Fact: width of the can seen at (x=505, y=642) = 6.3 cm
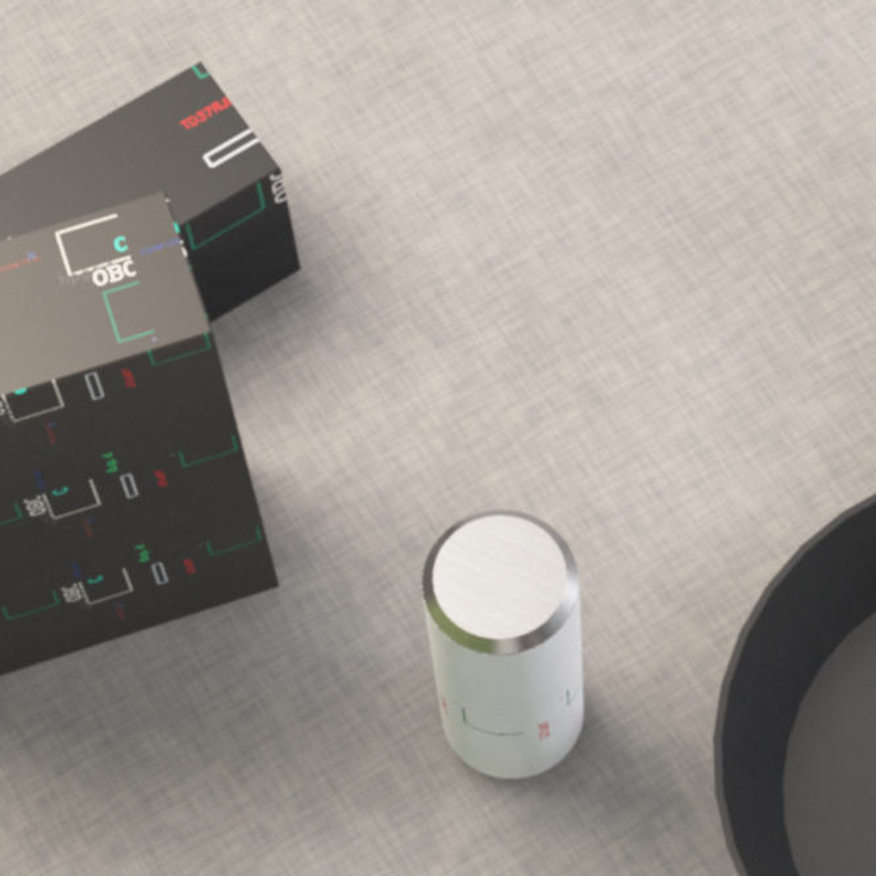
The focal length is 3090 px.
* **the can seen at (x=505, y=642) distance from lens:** 126.6 cm.
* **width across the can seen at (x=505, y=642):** 6.3 cm.
